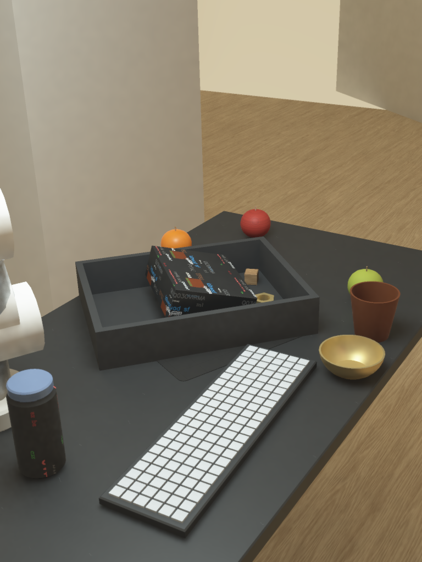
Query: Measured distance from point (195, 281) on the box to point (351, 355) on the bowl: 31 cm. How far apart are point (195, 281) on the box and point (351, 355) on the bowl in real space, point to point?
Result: 31 cm
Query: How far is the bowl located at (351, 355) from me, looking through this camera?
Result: 127 cm
